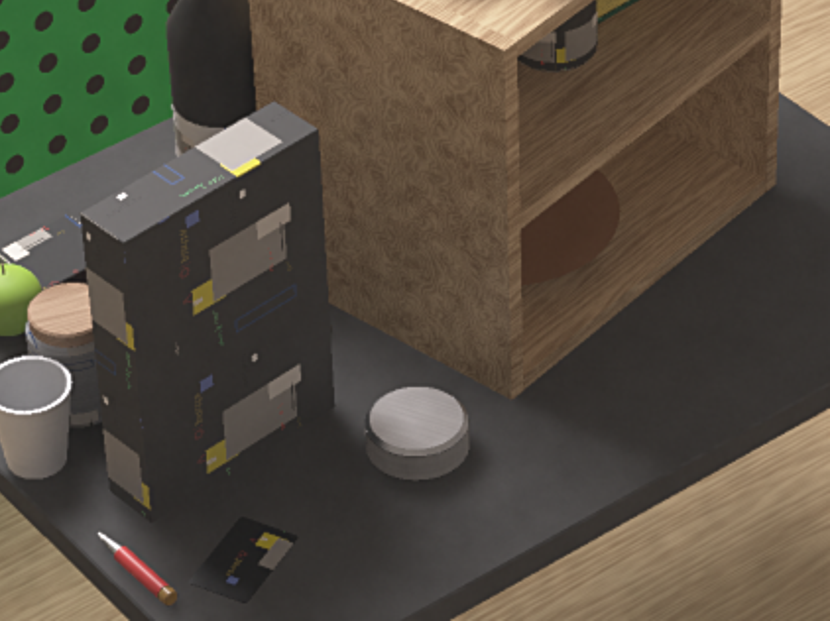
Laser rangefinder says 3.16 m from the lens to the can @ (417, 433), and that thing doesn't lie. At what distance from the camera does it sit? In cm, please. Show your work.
Depth = 316.0 cm (as stated)
No estimate is needed, so the answer is 316.0 cm.
